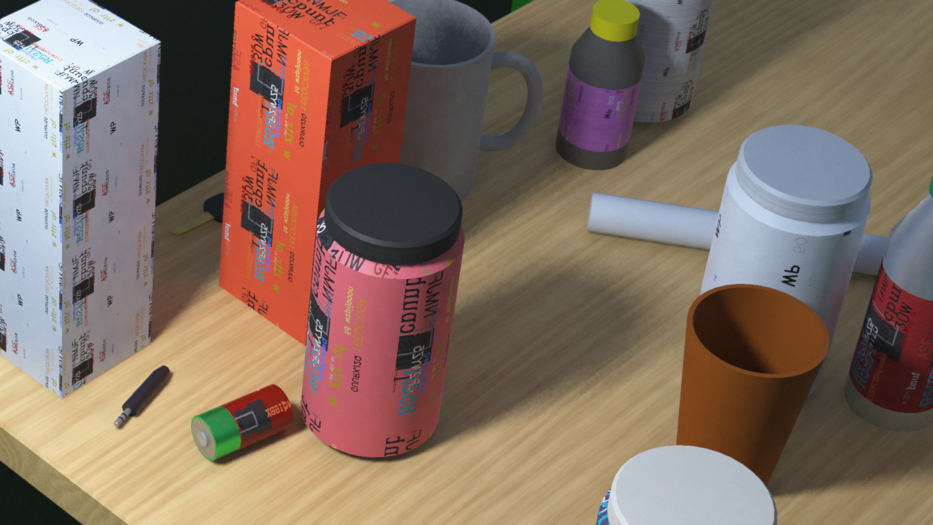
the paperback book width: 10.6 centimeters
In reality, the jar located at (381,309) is 7.6 centimeters wide.
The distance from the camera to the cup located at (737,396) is 115.7 centimeters.
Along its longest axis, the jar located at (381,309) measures 16.3 centimeters.
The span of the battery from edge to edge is 2.6 centimeters.
